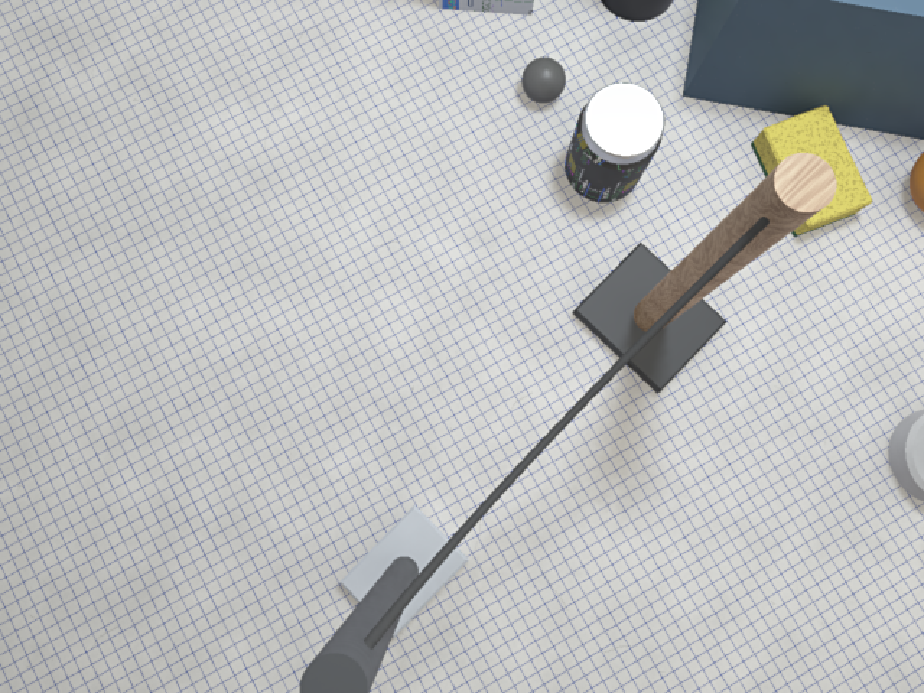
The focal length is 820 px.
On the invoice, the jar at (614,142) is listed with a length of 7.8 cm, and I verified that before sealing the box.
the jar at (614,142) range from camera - 46.7 cm
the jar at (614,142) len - 7.8 cm
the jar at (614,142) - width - 4.8 cm
